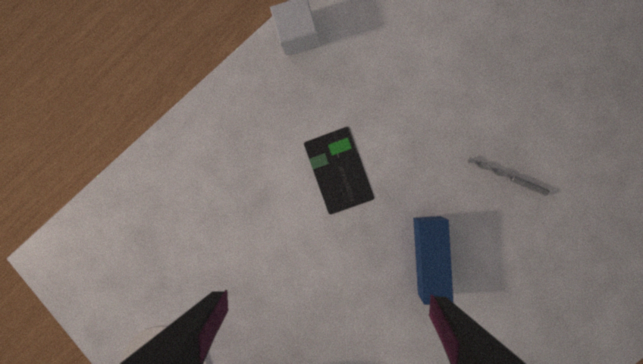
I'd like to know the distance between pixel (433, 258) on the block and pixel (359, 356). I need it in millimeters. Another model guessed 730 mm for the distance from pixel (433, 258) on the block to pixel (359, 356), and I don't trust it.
142 mm
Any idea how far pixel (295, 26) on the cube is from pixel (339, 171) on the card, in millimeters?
155 mm
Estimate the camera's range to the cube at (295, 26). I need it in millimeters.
352 mm
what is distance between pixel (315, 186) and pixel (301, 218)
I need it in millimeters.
39 mm
